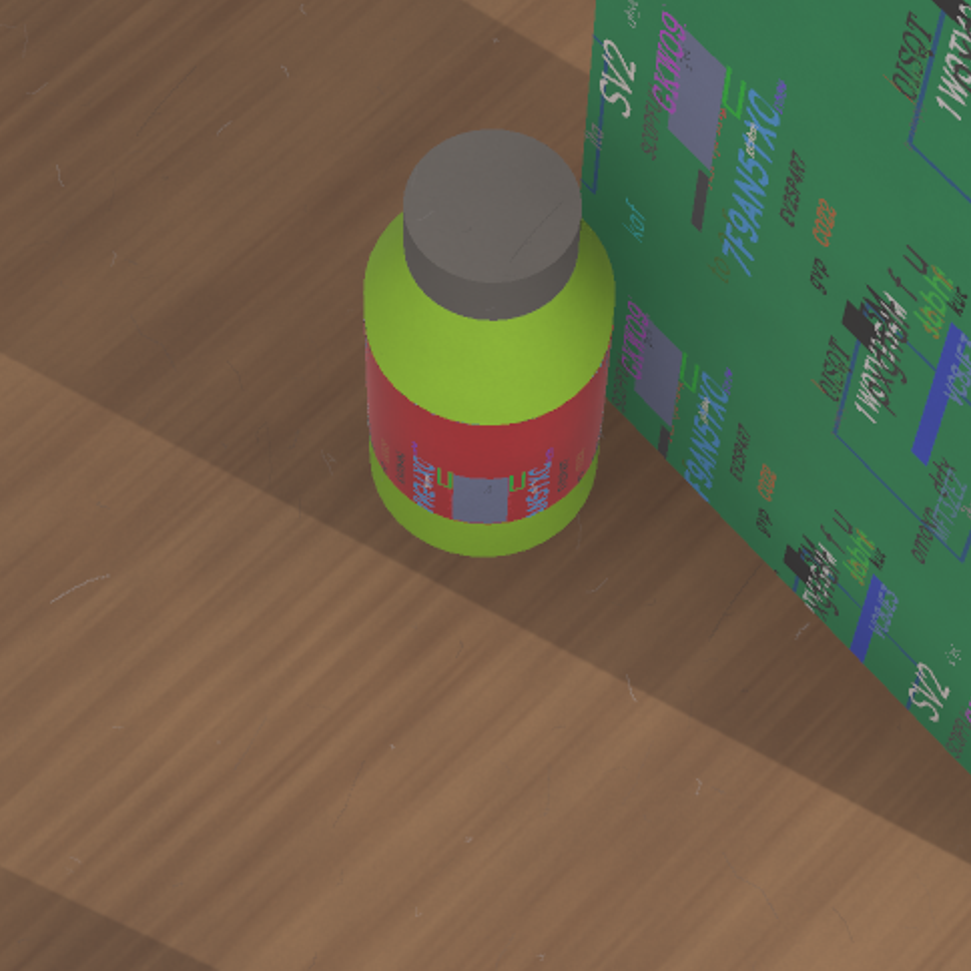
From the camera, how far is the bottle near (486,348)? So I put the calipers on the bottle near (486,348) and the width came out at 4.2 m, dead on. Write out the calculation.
4.2 m can't be right, so I'll go by the picture.
Real span ≈ 4.2 cm
Edge pixels: (366, 333), (608, 352)
Apparent span = √((608 − 366)² + (352 − 333)²) = 243 px
Focal length ≈ 3080 px
Distance from the camera = focal length × real span ÷ apparent span = 3080 × 4.2 ÷ 243 = 53.2 cm
